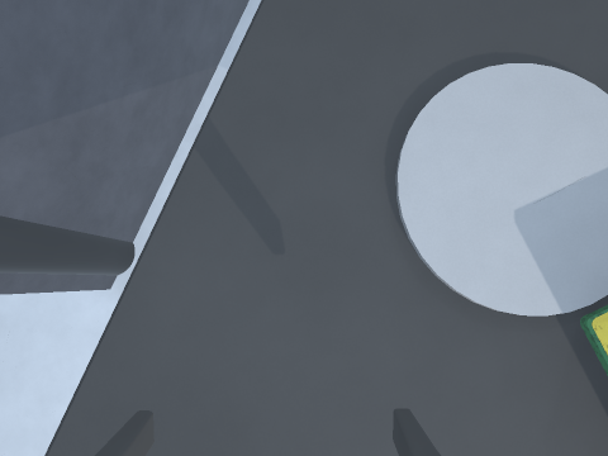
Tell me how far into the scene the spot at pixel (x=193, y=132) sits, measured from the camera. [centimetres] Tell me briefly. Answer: About 81.3 cm from the camera.
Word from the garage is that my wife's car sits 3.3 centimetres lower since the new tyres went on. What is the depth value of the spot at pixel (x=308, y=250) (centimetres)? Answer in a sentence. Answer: The spot at pixel (x=308, y=250) sits about 16.5 cm away.
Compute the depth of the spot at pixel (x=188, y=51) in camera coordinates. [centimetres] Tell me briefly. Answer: Approximately 69.8 cm.
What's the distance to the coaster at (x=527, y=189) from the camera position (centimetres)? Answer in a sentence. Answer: The depth is 16.1 cm.
